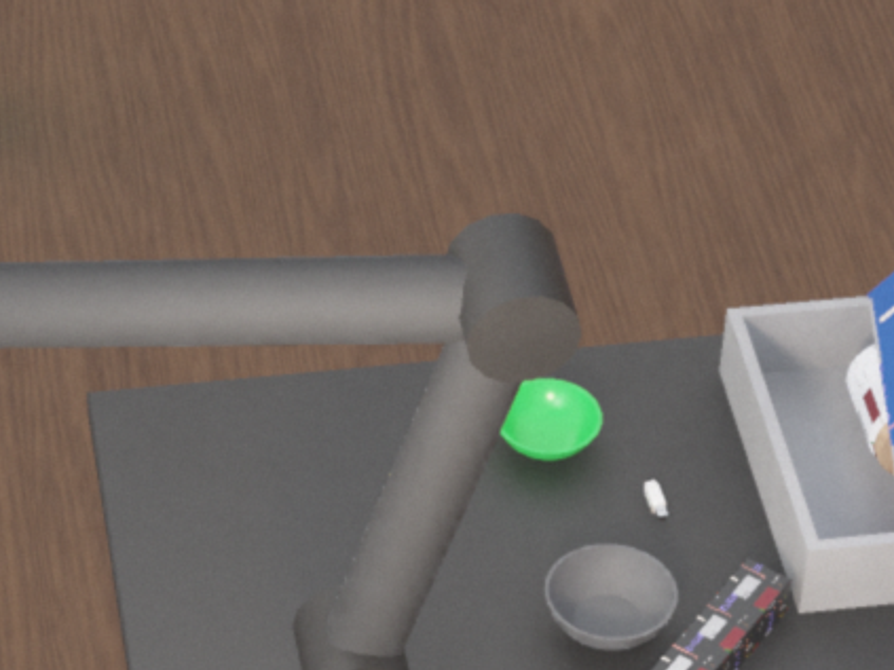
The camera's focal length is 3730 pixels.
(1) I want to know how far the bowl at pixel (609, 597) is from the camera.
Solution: The depth of the bowl at pixel (609, 597) is 3.1 m.
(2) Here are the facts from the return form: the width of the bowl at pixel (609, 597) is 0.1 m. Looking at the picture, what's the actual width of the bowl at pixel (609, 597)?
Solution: The width across the bowl at pixel (609, 597) works out to 0.1 m.
